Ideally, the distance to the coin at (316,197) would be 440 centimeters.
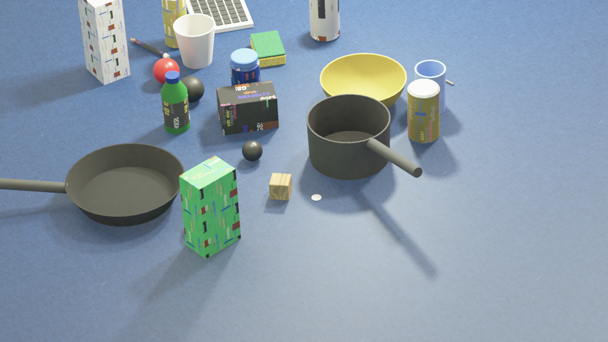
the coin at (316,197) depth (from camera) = 379 centimeters
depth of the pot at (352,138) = 394 centimeters
